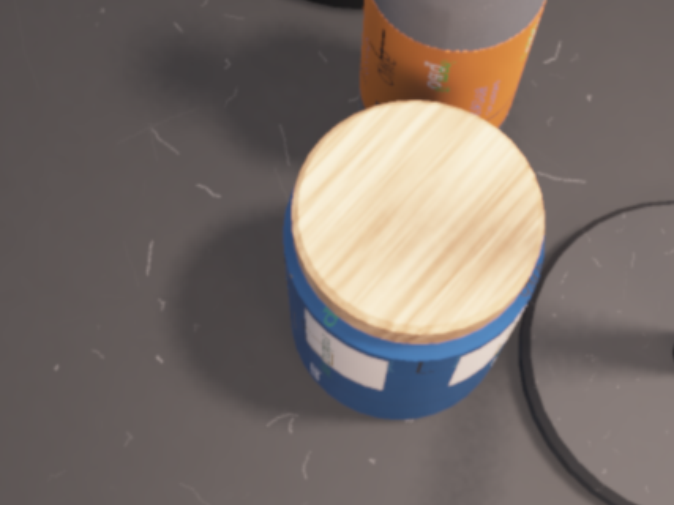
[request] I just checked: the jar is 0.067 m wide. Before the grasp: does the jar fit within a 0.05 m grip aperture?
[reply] no
